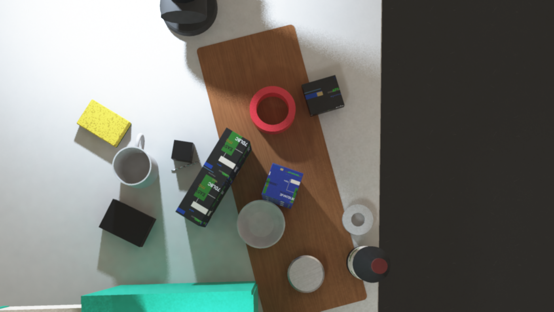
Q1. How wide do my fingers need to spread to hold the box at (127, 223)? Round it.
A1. roughly 7cm

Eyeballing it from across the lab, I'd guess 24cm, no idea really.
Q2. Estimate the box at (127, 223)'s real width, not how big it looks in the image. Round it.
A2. roughly 7cm

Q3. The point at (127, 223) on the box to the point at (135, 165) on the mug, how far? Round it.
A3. roughly 14cm

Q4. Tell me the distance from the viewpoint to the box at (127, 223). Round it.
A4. roughly 178cm

